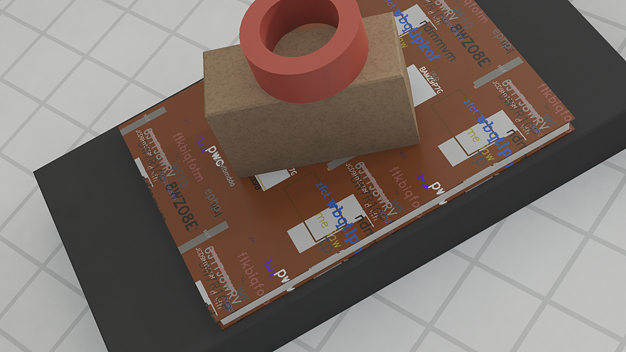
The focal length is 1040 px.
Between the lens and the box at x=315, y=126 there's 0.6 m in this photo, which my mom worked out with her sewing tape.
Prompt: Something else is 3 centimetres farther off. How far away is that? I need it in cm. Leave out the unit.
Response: 63

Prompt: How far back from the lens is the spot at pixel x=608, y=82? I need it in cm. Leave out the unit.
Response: 63.3

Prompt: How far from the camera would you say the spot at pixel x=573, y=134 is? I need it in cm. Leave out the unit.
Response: 62

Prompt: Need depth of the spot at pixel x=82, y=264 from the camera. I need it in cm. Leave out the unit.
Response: 65

